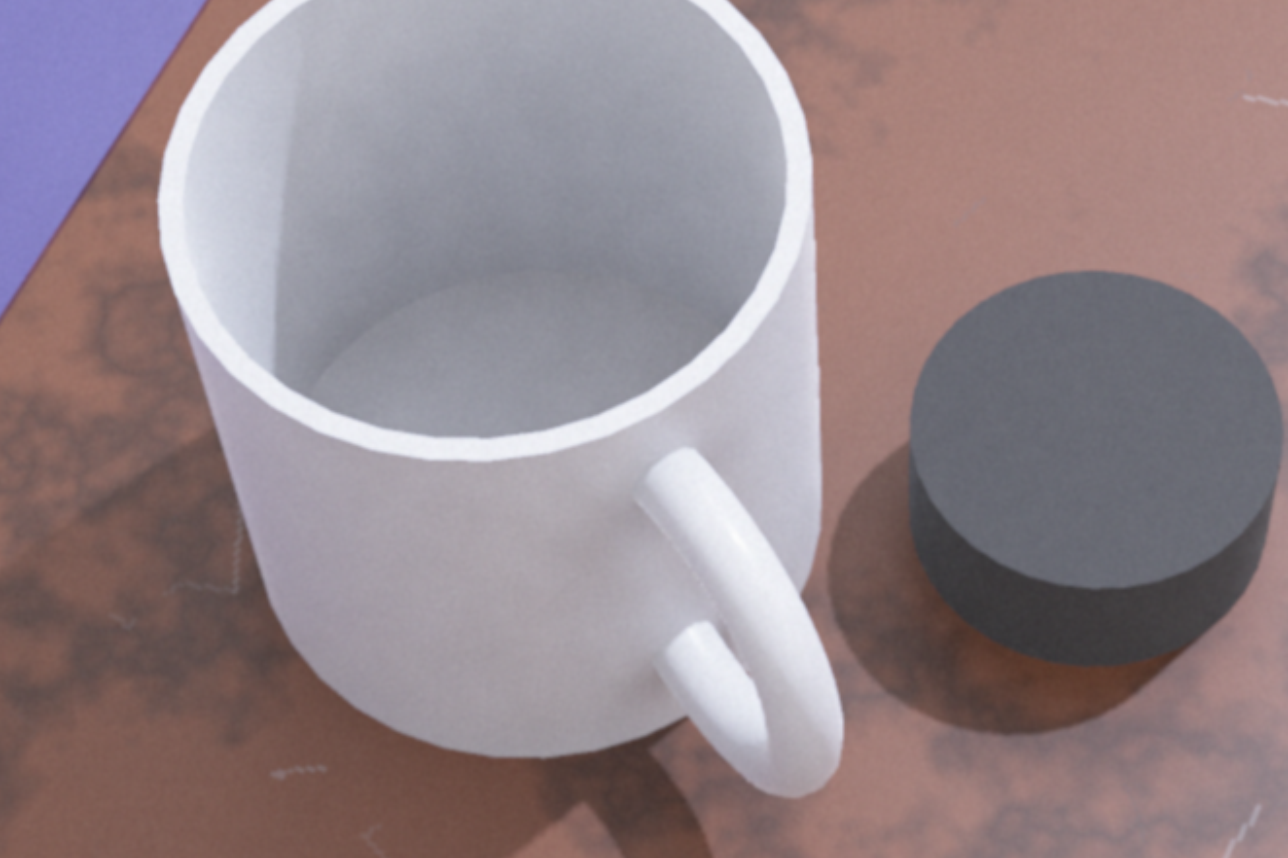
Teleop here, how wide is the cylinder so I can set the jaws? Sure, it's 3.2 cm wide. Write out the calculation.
True size = 3.2 cm (given)
There's nothing to calculate: the width is 3.2 cm.
